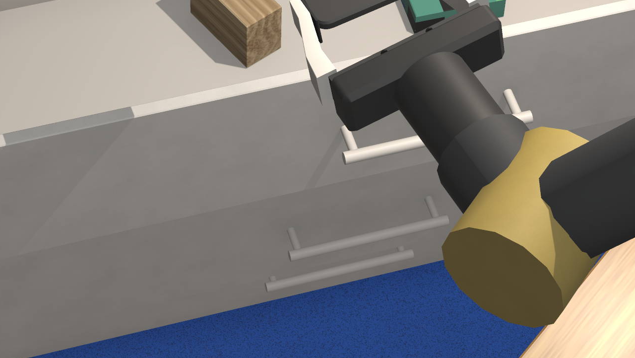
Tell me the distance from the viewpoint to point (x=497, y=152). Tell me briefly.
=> Roughly 1.36 m from the viewpoint.
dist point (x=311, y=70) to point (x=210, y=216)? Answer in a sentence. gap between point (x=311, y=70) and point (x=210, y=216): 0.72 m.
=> I get 0.72 m.
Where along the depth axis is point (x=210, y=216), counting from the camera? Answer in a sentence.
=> It's 2.26 m away.
